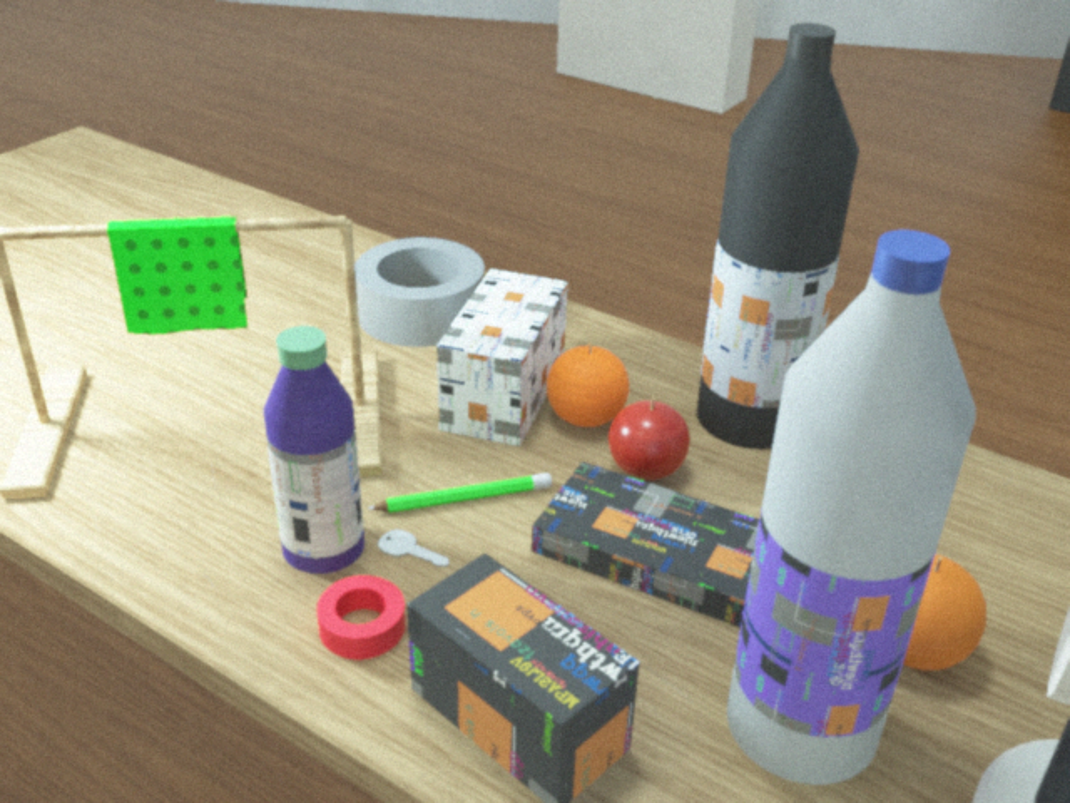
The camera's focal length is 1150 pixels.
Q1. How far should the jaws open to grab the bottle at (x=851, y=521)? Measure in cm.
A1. Approximately 8.4 centimetres.

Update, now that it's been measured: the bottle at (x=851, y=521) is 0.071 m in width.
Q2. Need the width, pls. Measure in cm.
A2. It's 7.1 centimetres, as stated.

